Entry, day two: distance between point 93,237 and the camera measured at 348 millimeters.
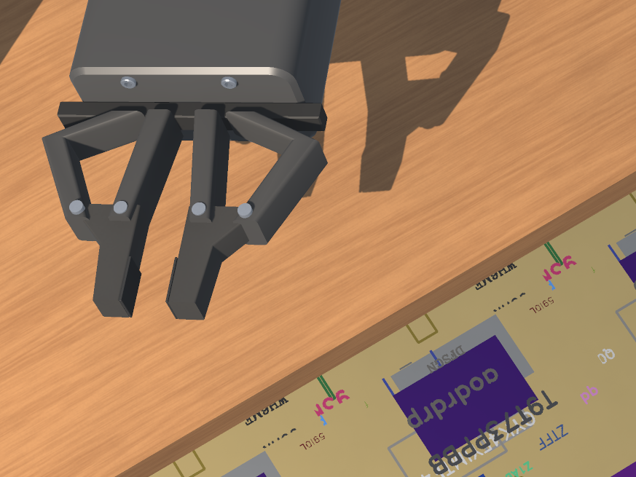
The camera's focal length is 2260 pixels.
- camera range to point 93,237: 348 millimeters.
